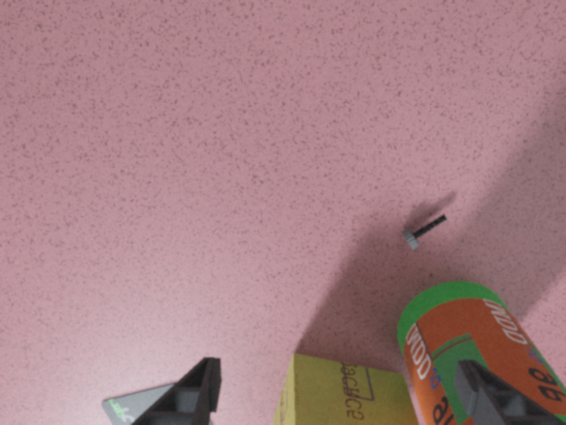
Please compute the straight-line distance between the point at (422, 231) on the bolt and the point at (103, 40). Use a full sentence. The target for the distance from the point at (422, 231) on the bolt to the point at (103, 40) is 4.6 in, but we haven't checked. Measured in 3D, the distance from the point at (422, 231) on the bolt to the point at (103, 40) is 6.3 in.
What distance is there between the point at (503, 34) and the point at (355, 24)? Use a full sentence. Between the point at (503, 34) and the point at (355, 24), the distance is 2.4 in.
